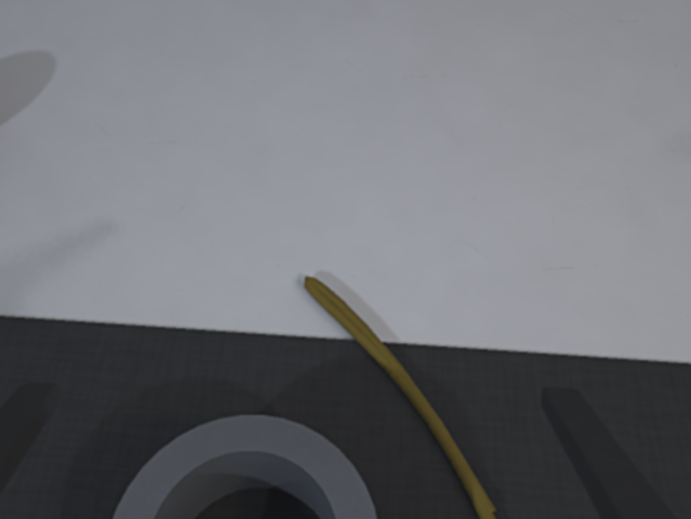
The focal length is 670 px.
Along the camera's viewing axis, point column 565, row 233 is 429 millimeters out.
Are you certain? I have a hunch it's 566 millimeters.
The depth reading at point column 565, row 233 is 429 millimeters.
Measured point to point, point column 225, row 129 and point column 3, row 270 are 176 millimeters apart.
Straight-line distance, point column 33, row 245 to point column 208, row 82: 184 millimeters.
